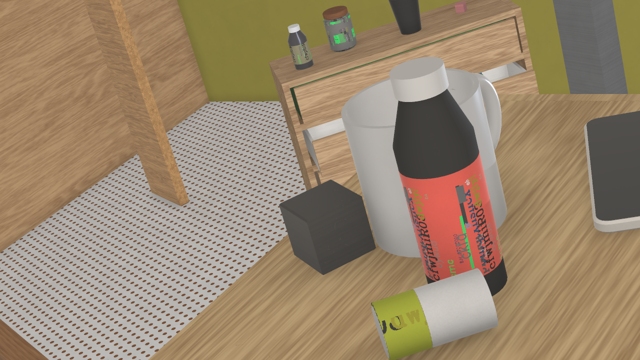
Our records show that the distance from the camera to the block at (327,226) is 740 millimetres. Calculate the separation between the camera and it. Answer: Based on your figure, 740 millimetres.
